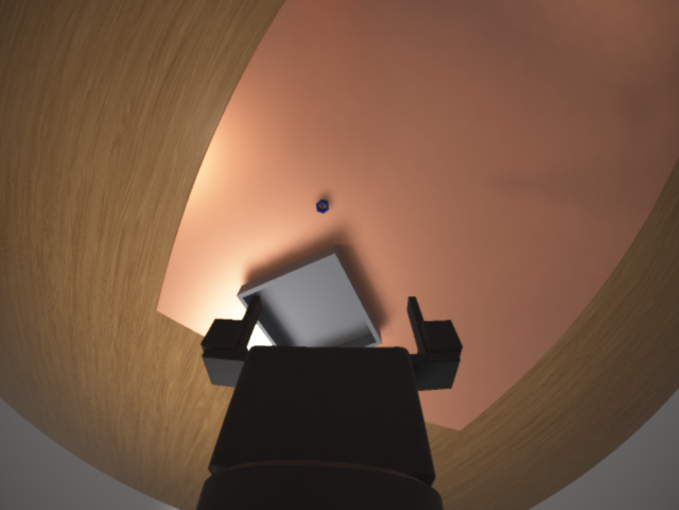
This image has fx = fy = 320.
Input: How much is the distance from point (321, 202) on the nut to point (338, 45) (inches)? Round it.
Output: 8 in.
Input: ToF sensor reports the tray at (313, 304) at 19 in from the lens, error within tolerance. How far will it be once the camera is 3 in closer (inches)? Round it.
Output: 16 in.
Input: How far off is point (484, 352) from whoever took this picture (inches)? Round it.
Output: 21 in.
